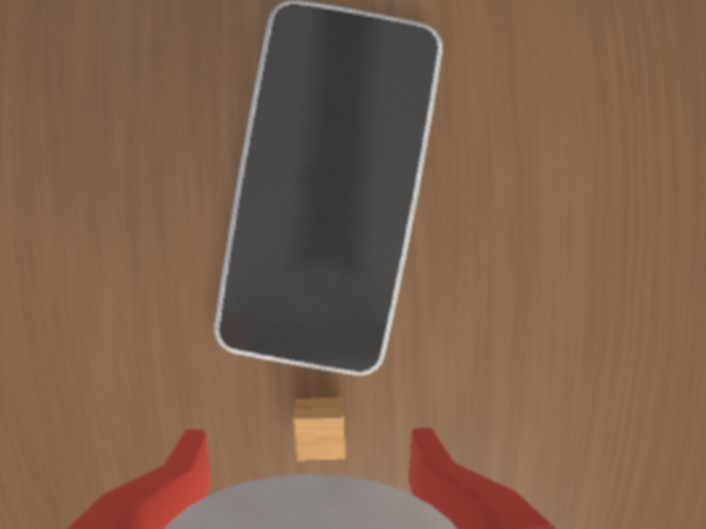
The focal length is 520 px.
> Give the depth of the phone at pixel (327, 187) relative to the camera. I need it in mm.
199 millimetres
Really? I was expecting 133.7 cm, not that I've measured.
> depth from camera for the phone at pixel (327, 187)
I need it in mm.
199 millimetres
